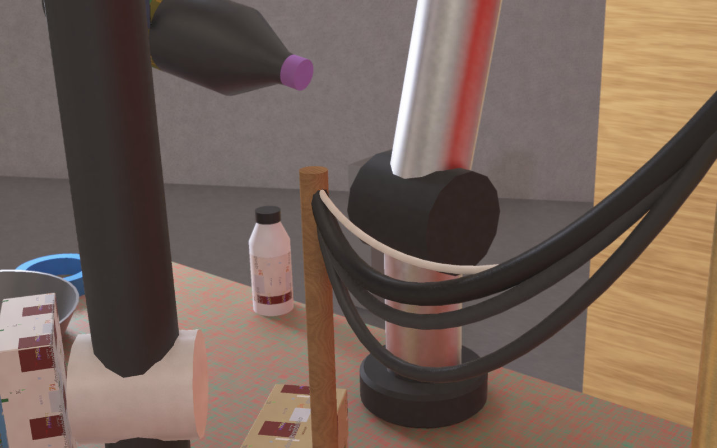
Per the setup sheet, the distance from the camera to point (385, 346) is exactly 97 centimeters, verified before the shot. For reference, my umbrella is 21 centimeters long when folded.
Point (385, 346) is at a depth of 97 centimeters.
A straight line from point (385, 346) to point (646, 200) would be 62.8 centimeters long.
